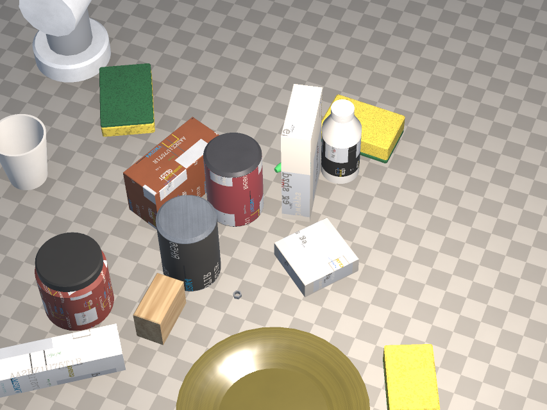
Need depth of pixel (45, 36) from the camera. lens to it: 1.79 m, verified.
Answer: It's 1.79 m away.
